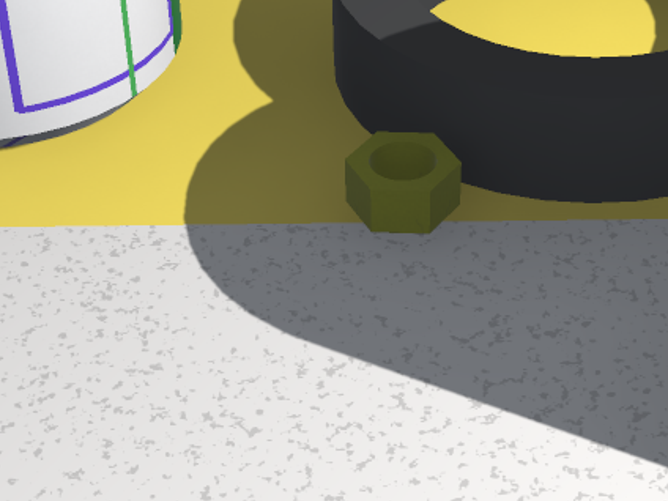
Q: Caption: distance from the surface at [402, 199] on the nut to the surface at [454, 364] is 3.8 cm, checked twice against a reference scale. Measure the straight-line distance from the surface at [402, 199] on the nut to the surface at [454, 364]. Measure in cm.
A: Straight line: 3.8 cm.
